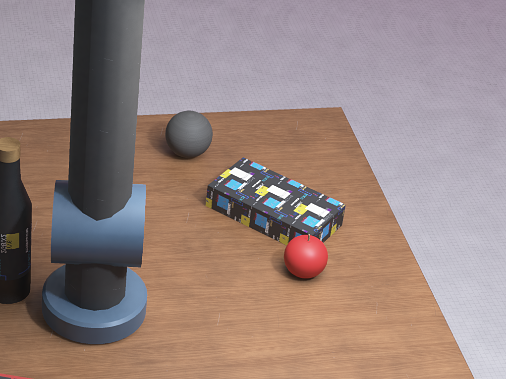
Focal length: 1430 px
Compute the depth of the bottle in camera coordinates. around 1.77 m
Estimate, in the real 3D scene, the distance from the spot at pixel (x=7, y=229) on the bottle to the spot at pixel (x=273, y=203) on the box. around 0.41 m
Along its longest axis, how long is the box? around 0.18 m
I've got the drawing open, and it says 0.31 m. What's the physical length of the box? 0.31 m
